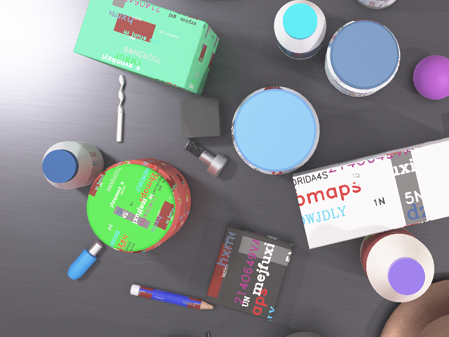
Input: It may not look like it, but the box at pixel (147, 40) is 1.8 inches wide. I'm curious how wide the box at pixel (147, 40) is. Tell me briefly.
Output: It's 1.8 inches, as stated.
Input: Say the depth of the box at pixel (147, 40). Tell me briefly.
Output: 27.3 inches.
